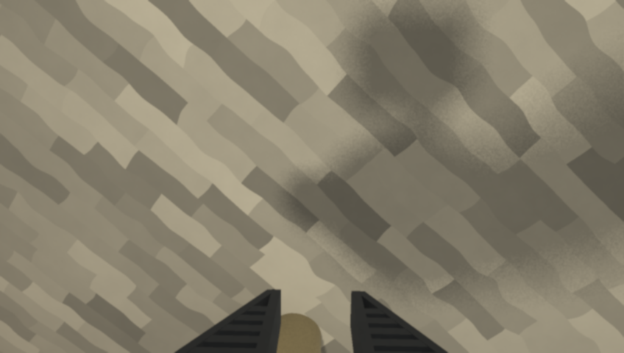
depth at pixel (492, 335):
14.1 inches
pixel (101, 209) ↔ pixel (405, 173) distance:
10.5 inches
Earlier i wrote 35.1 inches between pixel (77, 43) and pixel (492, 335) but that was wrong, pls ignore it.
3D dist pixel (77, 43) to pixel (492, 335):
16.3 inches
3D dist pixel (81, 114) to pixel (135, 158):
2.1 inches
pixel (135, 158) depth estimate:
13.4 inches
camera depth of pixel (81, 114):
13.1 inches
